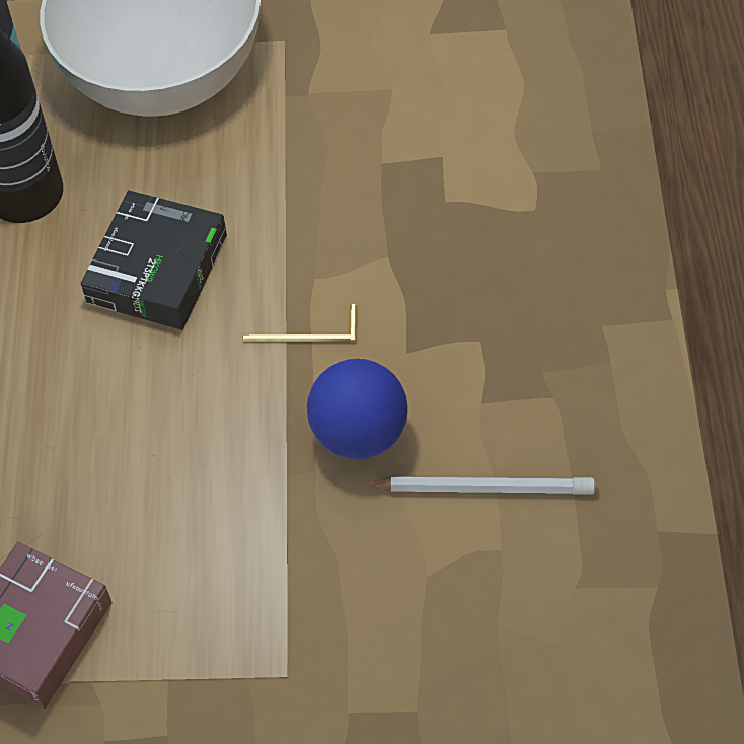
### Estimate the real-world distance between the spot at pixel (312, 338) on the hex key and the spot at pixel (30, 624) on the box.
about 28.6 cm

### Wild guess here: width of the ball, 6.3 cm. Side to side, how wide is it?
about 6.5 cm

